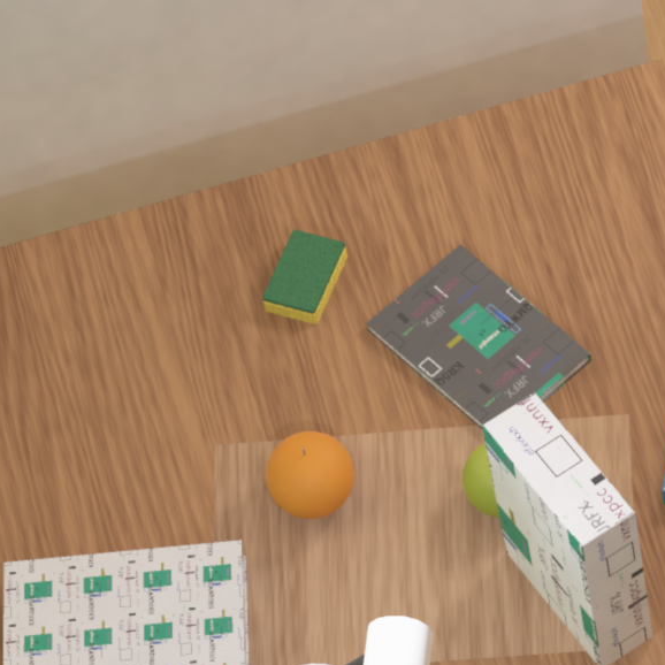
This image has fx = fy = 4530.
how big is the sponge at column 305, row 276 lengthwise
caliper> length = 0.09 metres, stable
0.09 metres
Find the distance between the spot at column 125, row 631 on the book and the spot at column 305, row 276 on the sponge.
0.42 metres
